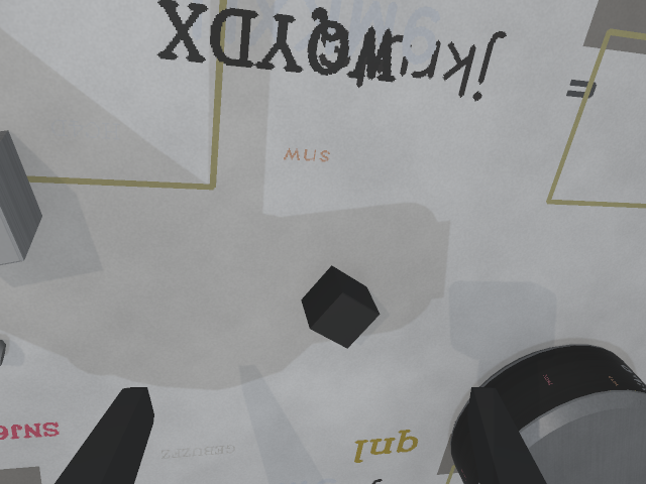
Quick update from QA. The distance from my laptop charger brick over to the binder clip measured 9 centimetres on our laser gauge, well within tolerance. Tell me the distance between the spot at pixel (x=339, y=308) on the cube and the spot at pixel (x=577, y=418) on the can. 9.8 centimetres
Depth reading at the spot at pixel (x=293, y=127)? 16.8 centimetres
